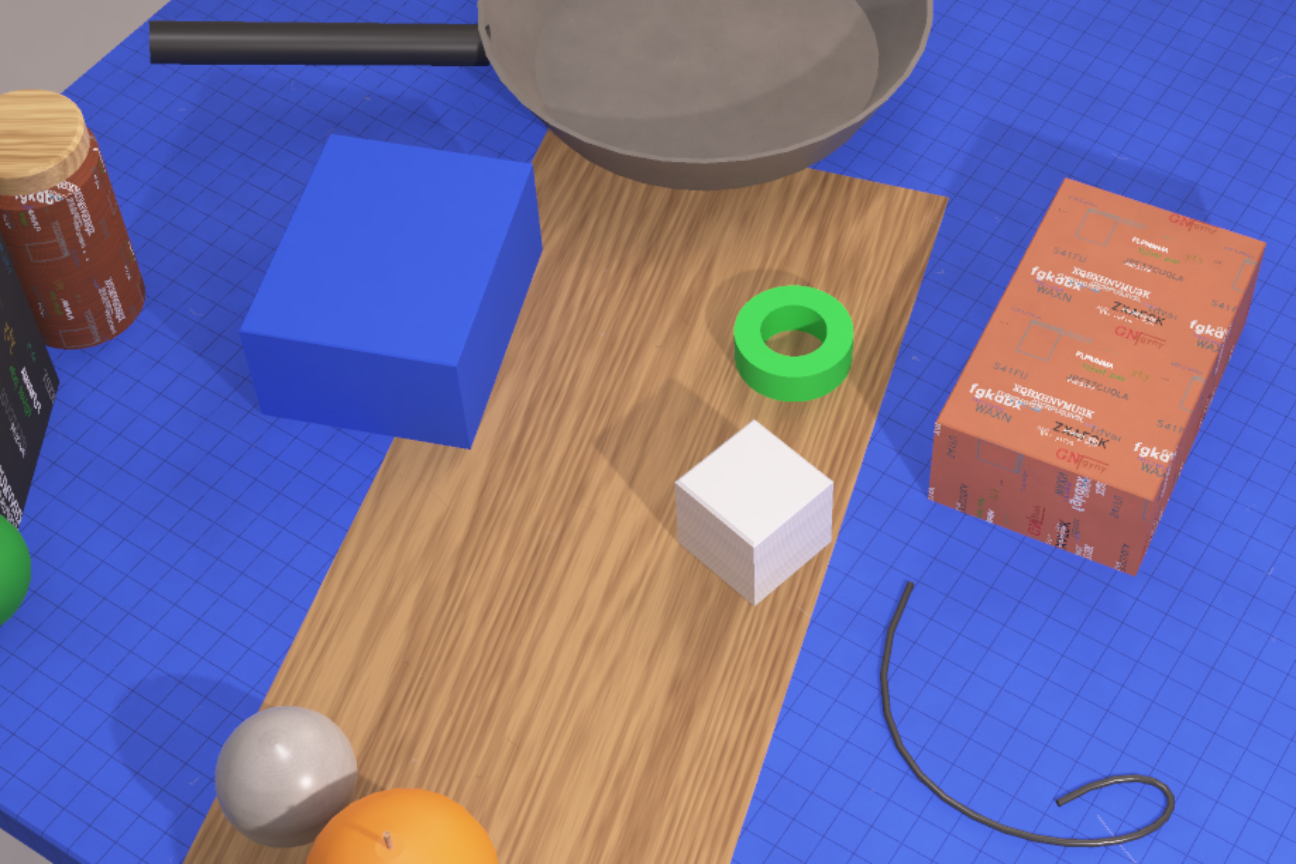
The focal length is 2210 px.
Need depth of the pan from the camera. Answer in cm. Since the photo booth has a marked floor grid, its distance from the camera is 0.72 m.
72
